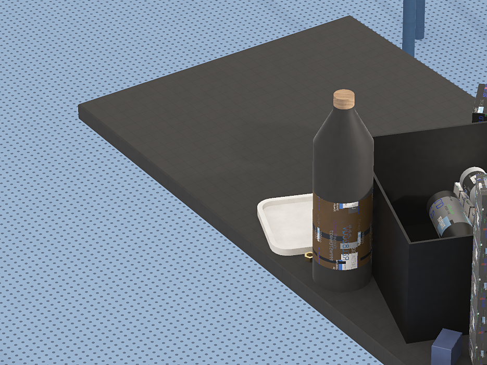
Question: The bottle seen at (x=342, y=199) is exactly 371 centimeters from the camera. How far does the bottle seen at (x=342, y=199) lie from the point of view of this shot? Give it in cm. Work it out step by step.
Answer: Depth ~ 371.0 cm (your figure)
No estimate is needed, so the answer is 371.0 cm.
